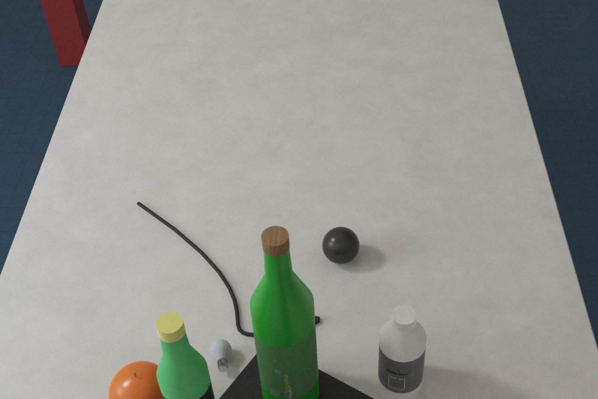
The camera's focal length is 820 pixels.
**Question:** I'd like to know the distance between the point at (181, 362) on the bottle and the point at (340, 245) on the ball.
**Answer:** Approx. 366 millimetres.

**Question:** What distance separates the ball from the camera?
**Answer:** Approx. 1207 millimetres.

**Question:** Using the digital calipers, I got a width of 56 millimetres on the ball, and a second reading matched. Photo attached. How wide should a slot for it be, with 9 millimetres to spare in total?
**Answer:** 65 millimetres.

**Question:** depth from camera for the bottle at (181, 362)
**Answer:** Approx. 926 millimetres.

